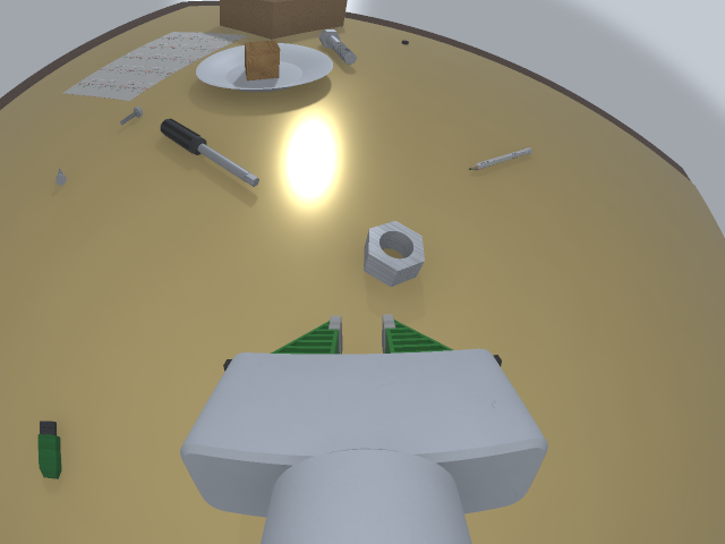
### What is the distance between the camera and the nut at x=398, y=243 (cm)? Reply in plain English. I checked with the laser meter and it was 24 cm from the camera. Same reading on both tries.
Measured from the camera, the nut at x=398, y=243 is 24 cm away.

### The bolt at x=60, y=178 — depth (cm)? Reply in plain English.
In camera coordinates, the bolt at x=60, y=178 has a depth of 22.4 cm.

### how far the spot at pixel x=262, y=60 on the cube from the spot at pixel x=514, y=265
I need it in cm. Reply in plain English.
The straight-line distance between the spot at pixel x=262, y=60 on the cube and the spot at pixel x=514, y=265 is 37.9 cm.

